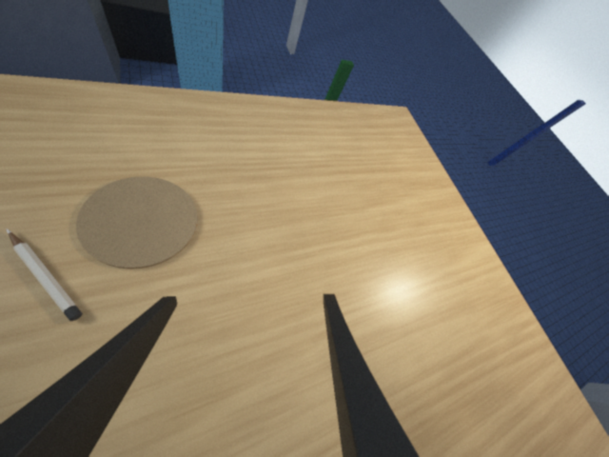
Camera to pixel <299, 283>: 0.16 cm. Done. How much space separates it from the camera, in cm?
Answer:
That 0.16 cm doesn't fit this picture. I'd estimate 25.8 cm.
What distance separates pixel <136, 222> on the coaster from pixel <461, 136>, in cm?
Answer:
286.4 cm
